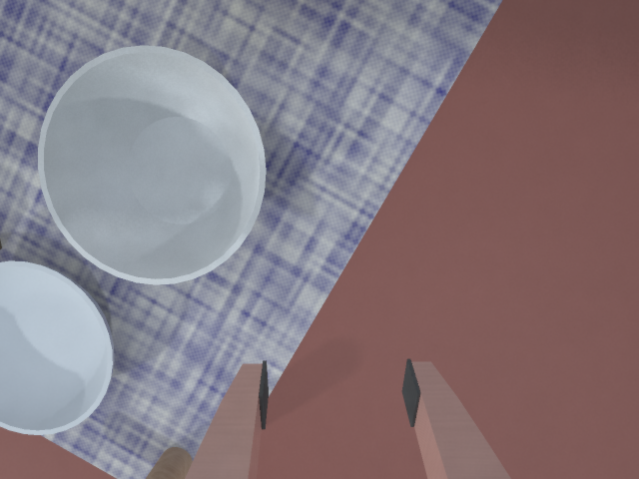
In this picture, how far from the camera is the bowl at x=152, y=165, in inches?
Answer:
The bowl at x=152, y=165 sits 9.2 inches from the camera.
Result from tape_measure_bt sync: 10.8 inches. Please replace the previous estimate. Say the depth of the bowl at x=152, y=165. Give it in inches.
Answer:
Seen from the camera, the bowl at x=152, y=165 lies at a depth of 10.8 inches.
